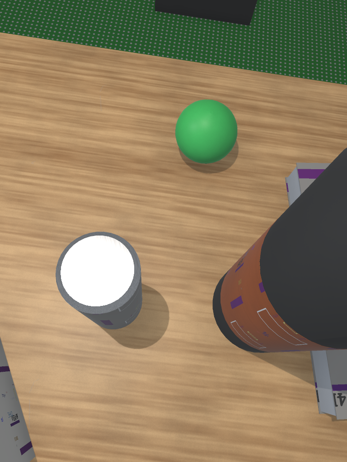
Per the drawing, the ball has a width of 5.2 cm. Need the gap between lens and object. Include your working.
True size: about 5.2 cm (as stated)
Endpoints: (183, 153), (228, 108)
Apparent size = sqrt((228 - 183)^2 + (153 - 108)^2) = 64 px
Focal length: about 360 px
Depth = focal length * true size / apparent size = 360 * 5.2 / 64 = 29.2 cm
